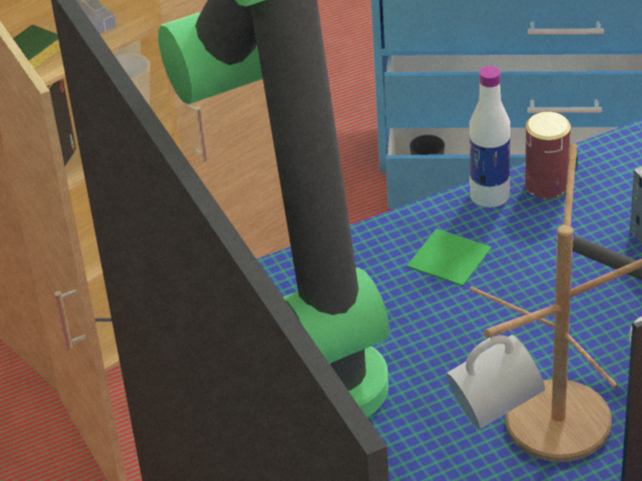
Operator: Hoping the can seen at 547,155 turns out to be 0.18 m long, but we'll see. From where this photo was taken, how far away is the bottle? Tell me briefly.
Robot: It's roughly 2.57 m from the lens.
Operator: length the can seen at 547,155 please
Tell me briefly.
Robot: 0.13 m.
